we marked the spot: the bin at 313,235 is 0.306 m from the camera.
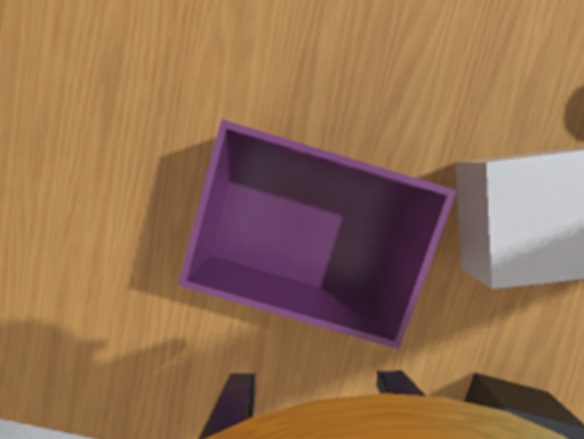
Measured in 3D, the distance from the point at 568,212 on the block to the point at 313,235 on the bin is 0.129 m.
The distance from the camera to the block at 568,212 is 0.258 m.
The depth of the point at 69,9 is 0.297 m.
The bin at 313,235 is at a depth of 0.306 m.
